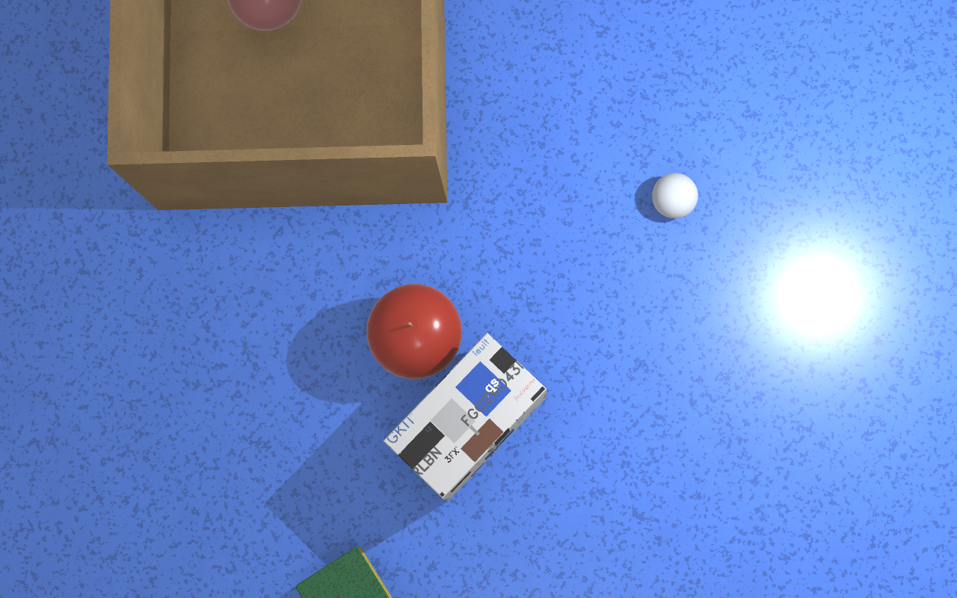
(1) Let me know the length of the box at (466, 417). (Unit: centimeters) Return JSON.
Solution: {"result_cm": 12}
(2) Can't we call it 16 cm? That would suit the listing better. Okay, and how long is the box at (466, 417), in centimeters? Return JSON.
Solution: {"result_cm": 12}
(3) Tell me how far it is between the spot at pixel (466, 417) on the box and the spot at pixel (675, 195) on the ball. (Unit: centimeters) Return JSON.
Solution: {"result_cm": 27}
